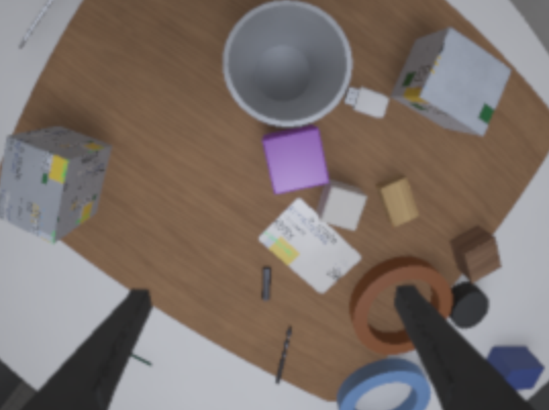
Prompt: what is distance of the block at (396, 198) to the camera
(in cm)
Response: 32.1 cm

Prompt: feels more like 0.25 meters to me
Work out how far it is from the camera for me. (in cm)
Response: 32.1 cm

